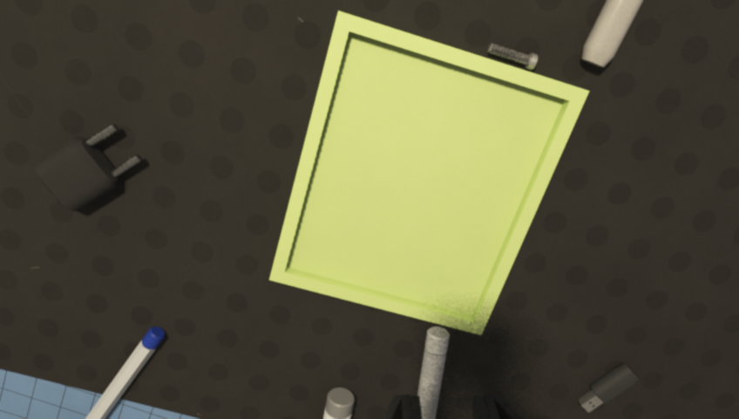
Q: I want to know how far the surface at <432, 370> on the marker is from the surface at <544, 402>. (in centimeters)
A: 8.6
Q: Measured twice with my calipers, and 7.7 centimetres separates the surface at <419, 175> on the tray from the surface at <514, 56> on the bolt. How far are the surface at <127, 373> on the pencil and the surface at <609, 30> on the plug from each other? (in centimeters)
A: 33.3
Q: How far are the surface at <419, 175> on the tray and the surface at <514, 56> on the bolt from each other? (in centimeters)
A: 7.7
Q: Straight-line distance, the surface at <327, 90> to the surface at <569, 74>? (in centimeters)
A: 12.5
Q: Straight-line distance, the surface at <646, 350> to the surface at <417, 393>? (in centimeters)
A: 14.8
